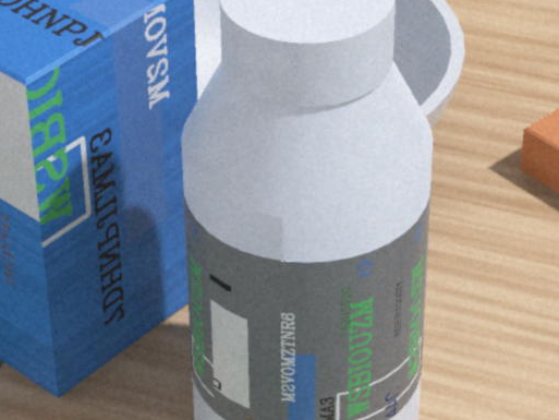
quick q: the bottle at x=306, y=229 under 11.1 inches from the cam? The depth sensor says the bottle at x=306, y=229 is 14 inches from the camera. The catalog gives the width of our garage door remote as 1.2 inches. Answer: no
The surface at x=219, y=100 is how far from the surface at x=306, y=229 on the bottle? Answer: The surface at x=306, y=229 on the bottle and the surface at x=219, y=100 are 1.1 inches apart.
